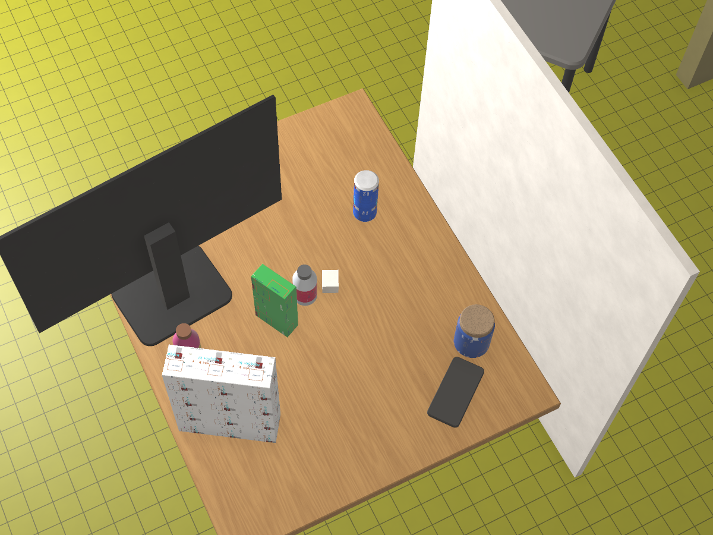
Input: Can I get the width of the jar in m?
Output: My estimate is 0.07 m.
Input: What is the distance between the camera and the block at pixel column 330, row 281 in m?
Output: Maybe 2.44 m.
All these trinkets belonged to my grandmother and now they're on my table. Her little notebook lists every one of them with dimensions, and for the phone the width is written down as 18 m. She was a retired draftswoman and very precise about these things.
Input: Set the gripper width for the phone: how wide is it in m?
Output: It looks closer to 0.07 m, so I'd double-check that 18 m.
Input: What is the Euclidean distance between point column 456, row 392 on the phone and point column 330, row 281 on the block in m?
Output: approx 0.36 m
